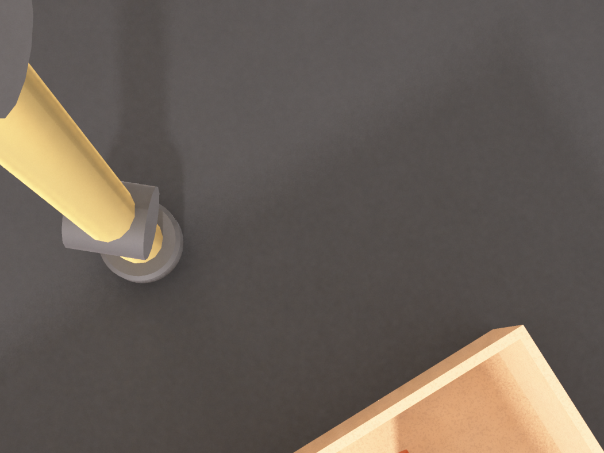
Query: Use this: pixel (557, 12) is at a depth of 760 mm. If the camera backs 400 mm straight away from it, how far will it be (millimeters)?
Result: 1160 mm
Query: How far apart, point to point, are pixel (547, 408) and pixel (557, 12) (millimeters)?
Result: 295 mm
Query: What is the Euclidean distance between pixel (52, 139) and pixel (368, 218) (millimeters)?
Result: 388 mm
